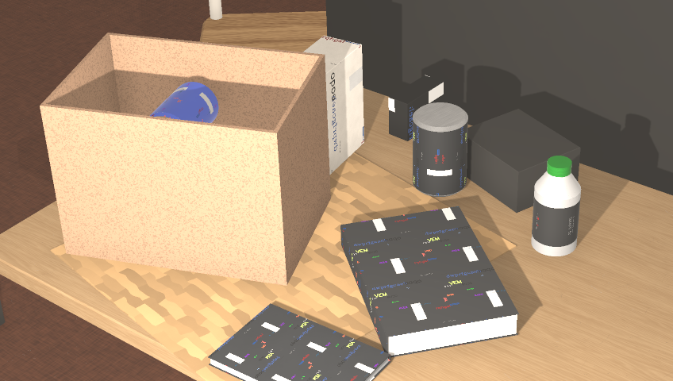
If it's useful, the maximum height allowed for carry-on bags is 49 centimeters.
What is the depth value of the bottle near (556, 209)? 163 centimeters
